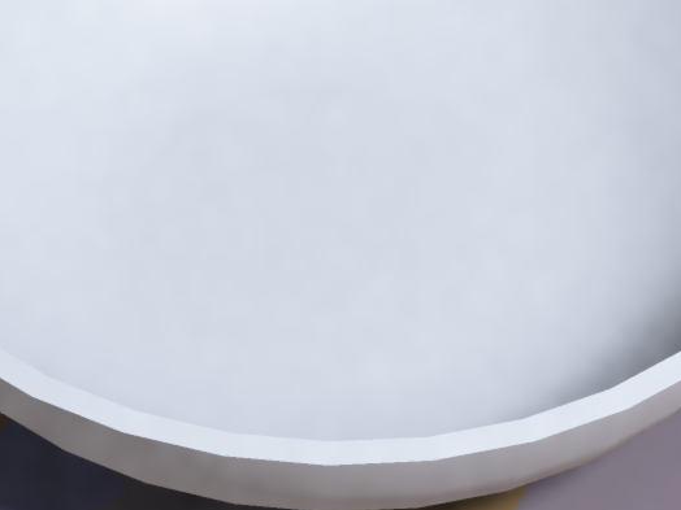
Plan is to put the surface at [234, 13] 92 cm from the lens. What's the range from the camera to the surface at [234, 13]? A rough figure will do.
Around 44 cm.
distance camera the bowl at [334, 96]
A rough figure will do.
That's 44 cm.
